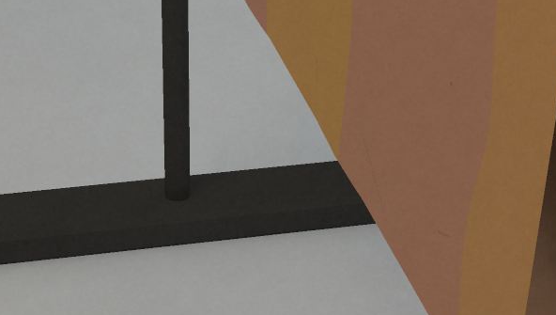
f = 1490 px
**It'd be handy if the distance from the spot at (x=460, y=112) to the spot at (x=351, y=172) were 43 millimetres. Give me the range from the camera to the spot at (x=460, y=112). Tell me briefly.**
Its depth is about 200 millimetres.

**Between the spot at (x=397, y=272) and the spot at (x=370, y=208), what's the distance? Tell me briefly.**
Just about 255 millimetres.

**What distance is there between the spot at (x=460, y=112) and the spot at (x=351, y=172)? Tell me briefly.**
Close to 54 millimetres.

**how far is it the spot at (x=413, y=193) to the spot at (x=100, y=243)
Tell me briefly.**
Around 289 millimetres.

